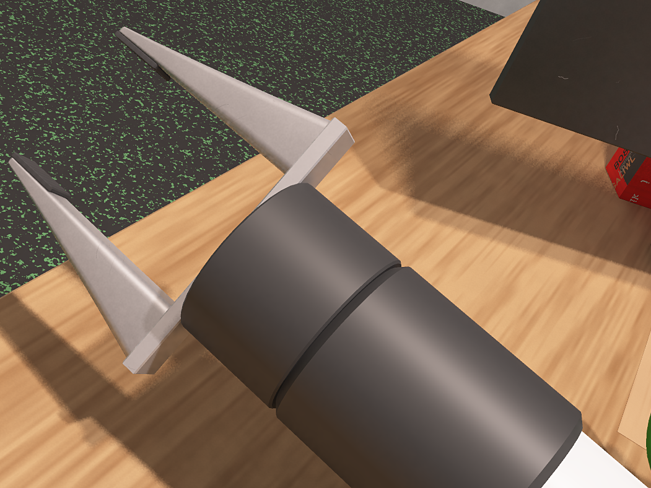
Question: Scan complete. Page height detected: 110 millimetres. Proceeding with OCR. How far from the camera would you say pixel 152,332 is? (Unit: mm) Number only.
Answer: 299

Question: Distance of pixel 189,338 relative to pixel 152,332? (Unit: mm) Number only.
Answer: 87

